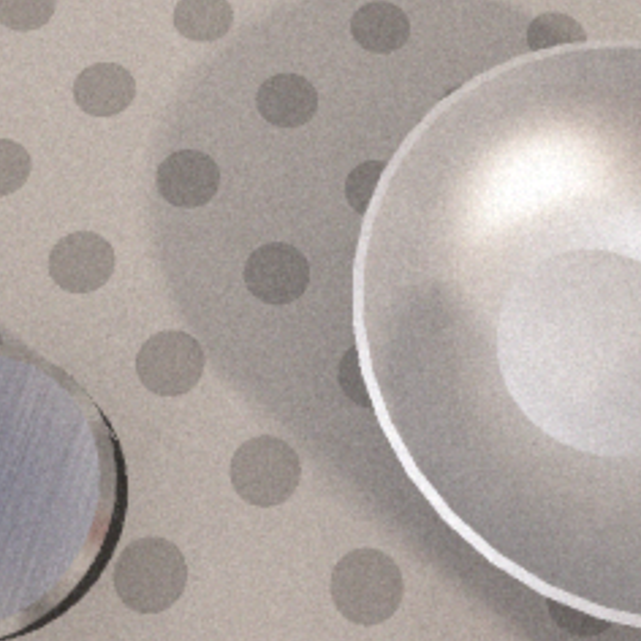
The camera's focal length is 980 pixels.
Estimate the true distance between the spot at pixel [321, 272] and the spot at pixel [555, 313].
approx. 80mm
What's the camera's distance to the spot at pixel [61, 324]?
approx. 328mm
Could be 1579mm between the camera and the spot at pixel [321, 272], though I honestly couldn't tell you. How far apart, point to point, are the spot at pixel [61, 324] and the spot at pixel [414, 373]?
approx. 119mm
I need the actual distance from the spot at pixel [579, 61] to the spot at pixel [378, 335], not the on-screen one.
approx. 110mm
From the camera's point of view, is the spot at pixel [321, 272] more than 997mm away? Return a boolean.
false
